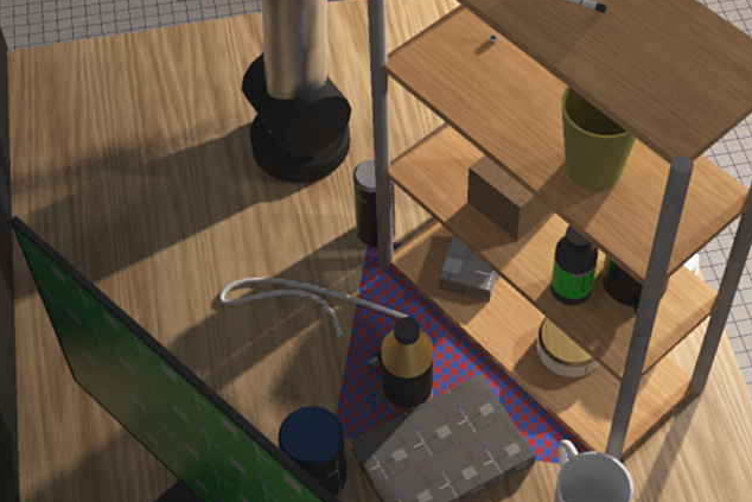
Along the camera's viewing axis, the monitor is 1.41 metres out.
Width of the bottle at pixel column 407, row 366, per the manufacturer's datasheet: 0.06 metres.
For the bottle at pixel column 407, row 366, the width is 0.06 metres.
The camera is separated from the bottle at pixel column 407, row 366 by 1.65 metres.
